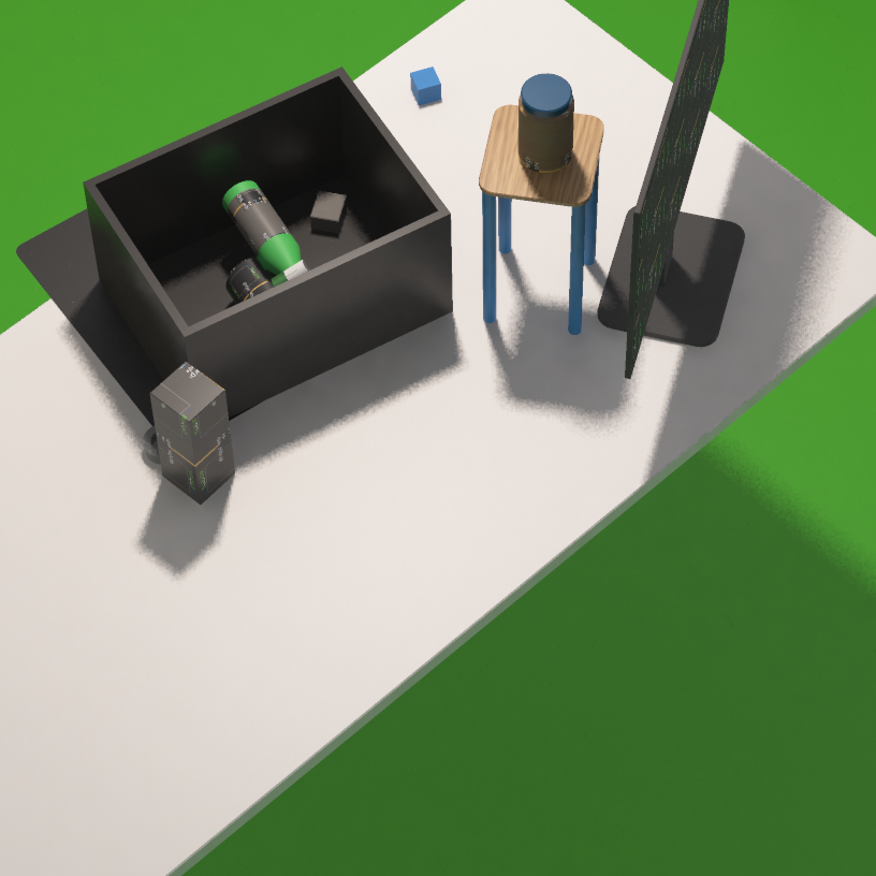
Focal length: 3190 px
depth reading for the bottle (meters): 4.36
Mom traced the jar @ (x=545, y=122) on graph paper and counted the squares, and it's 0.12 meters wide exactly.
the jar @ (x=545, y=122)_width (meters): 0.12
